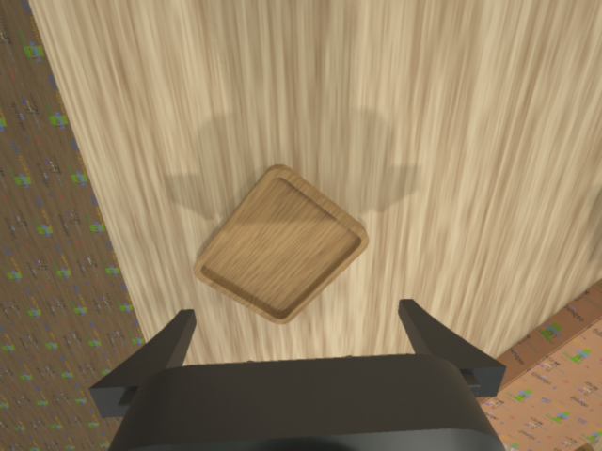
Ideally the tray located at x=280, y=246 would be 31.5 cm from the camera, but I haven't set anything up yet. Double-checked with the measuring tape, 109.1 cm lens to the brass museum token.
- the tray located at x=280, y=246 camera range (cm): 22.8
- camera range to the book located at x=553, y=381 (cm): 27.6
